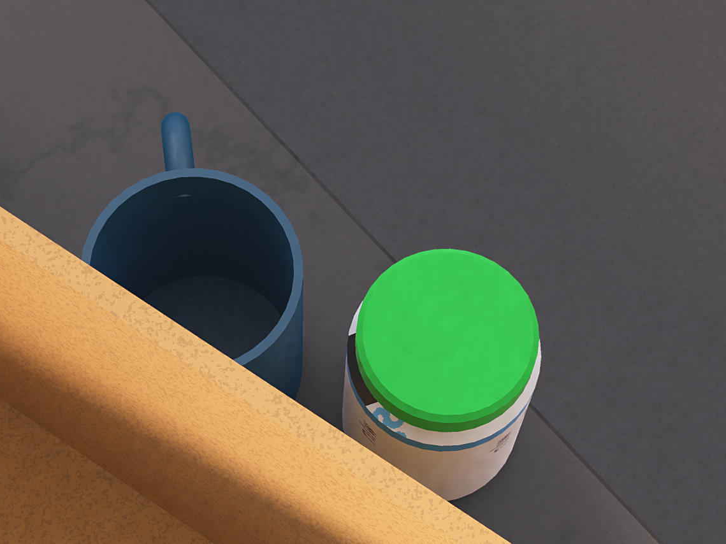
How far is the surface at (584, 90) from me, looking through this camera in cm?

173.4

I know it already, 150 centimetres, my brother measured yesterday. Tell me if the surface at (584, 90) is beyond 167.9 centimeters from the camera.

no

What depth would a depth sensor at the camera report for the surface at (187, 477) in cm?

57.9

